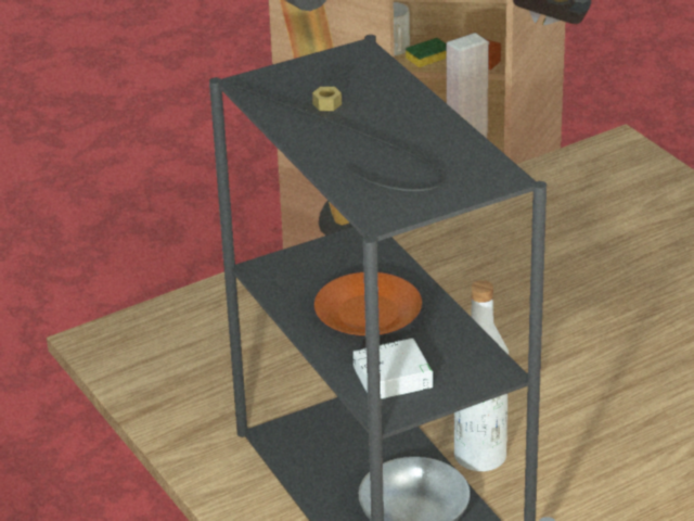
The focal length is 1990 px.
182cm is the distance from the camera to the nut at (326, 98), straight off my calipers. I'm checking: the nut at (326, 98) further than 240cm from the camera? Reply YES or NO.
NO
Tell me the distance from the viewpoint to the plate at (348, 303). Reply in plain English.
That's 194cm.
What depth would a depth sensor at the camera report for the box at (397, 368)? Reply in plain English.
Depth: 182cm.
